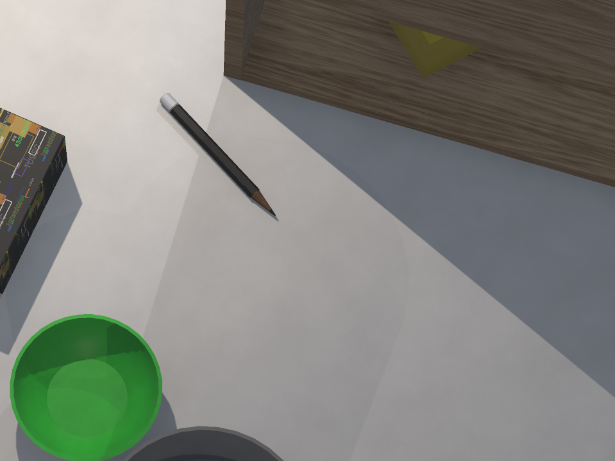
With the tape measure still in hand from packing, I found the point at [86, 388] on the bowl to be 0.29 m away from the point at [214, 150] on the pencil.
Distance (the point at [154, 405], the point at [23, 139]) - 0.31 m
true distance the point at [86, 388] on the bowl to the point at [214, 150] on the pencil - 0.29 m
